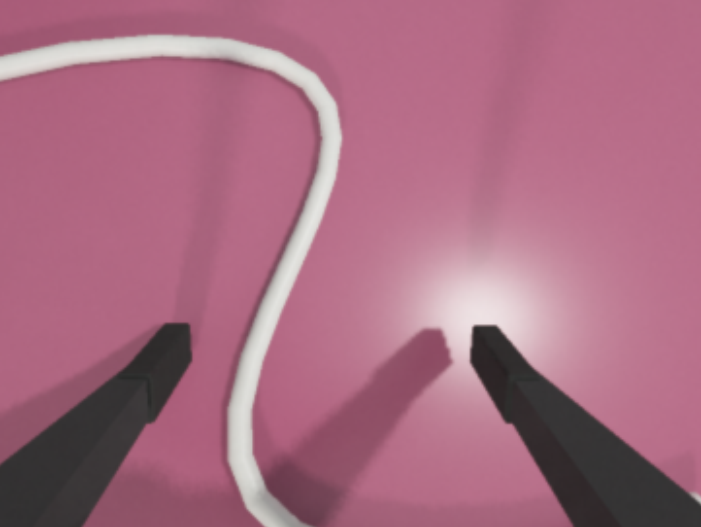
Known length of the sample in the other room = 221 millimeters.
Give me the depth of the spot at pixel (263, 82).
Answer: Depth: 151 millimeters.
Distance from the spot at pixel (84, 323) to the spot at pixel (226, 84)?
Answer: They're about 85 millimeters apart.
